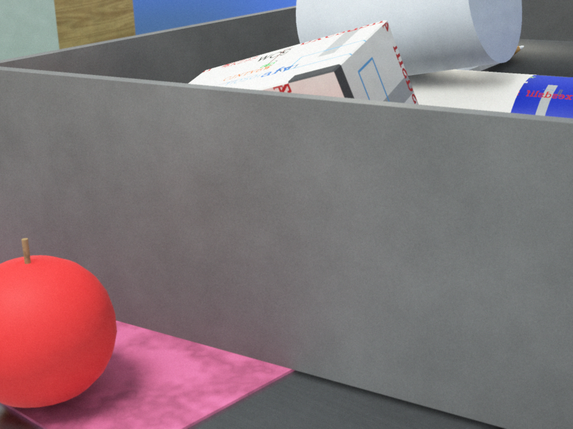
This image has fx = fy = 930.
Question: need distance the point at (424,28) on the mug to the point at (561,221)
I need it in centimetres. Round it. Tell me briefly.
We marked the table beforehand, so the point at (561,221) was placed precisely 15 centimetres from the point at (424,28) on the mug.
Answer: Straight-line distance, the point at (424,28) on the mug to the point at (561,221): 15 centimetres.

